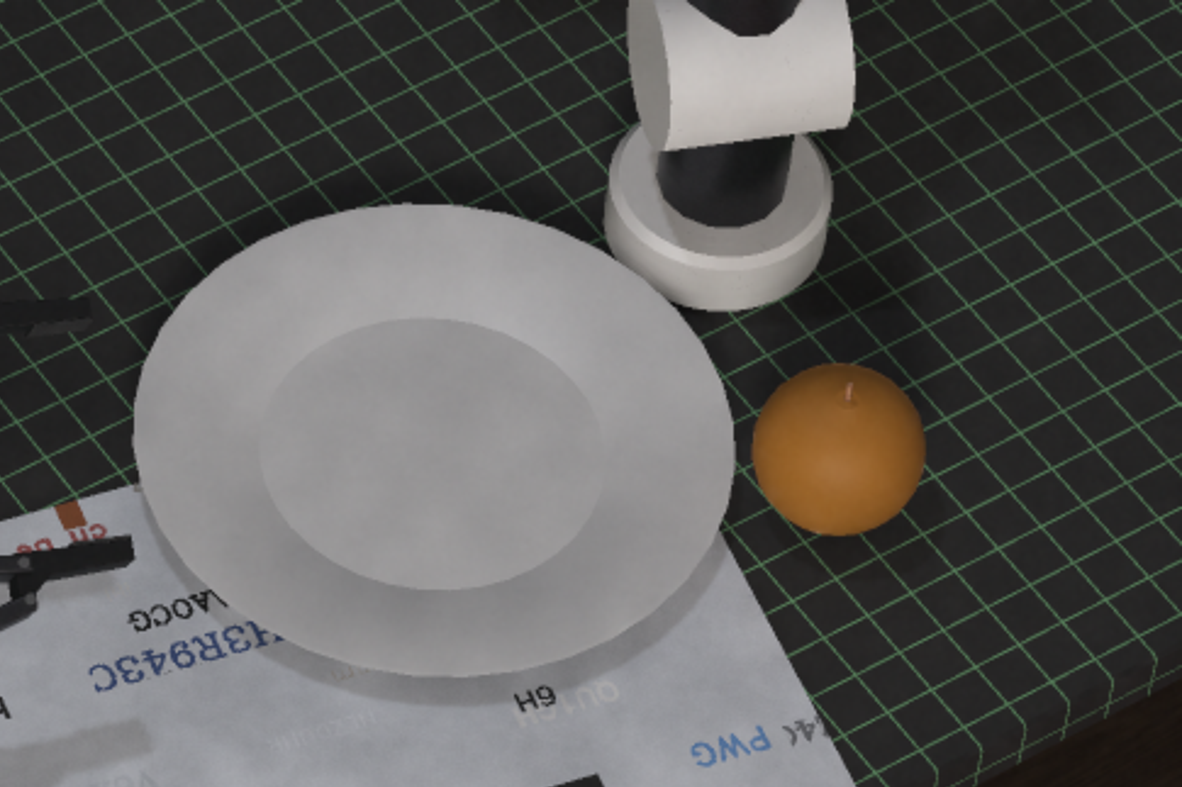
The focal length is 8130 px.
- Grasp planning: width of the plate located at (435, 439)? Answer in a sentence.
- I'd estimate 25 centimetres.
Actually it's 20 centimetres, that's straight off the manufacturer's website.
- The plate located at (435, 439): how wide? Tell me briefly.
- 20 centimetres, going by the figure you gave.
